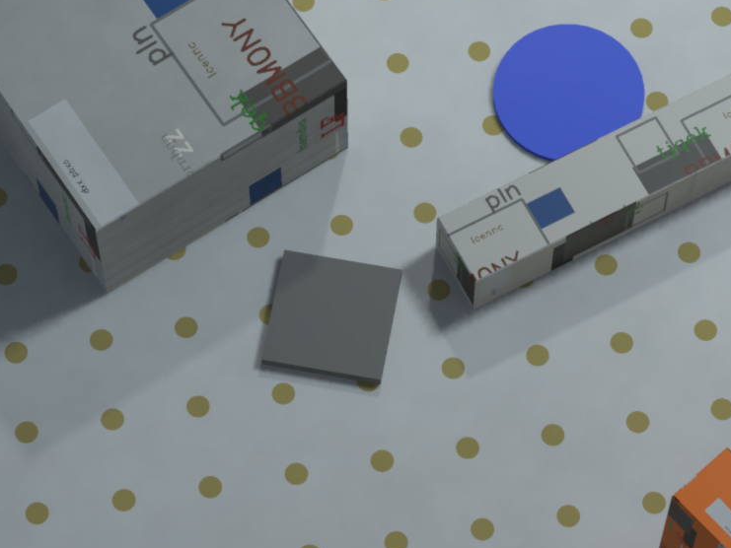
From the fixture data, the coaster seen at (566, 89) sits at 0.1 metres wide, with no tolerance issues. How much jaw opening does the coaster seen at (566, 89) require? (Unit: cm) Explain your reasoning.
Physical size = 10.0 cm, as given
So the width is 10.0 cm.
